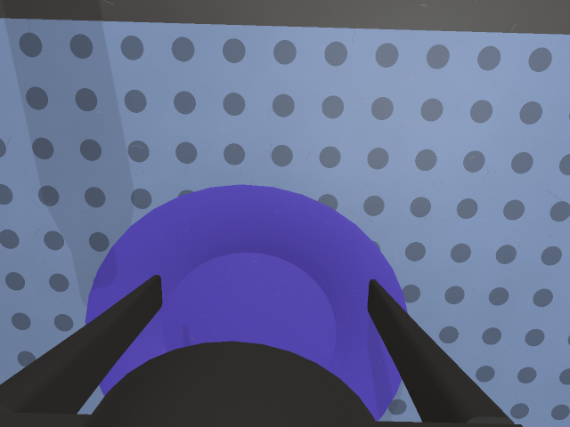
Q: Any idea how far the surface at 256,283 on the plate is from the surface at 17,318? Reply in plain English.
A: About 147 mm, straight-line.
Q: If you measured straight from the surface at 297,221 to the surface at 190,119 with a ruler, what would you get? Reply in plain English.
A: That's roughly 78 mm.
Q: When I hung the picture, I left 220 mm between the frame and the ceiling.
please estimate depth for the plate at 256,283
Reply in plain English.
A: Depth: 183 mm.
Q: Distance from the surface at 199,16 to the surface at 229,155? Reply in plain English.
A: Around 69 mm.
